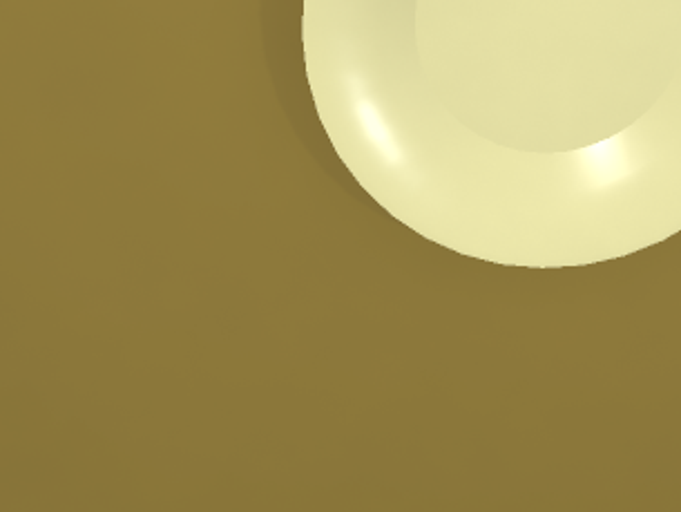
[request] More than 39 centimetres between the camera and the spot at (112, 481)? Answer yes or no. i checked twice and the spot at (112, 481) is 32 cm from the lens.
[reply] no
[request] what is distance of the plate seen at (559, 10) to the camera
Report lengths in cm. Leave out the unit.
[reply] 26
